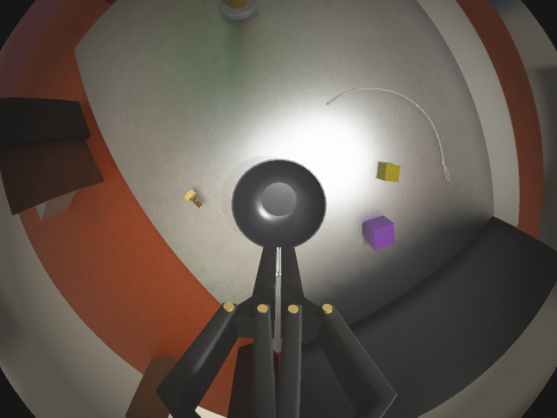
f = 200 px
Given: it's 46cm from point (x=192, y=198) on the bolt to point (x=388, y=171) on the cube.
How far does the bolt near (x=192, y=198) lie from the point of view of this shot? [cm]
44cm
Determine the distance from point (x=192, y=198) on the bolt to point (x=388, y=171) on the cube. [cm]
46cm
